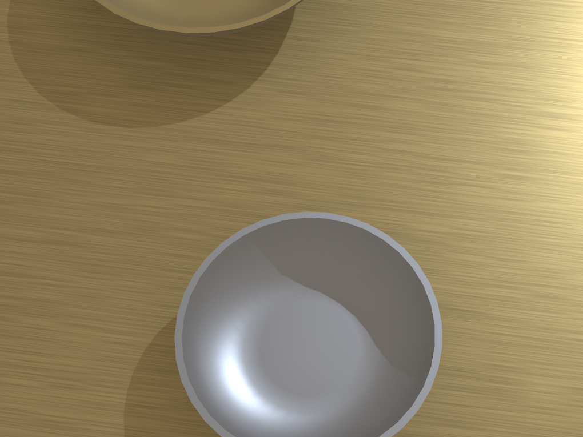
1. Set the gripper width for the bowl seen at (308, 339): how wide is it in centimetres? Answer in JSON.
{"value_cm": 10.9}
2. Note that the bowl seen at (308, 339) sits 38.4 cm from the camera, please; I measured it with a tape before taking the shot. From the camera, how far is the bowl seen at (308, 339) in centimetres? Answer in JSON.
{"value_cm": 38.4}
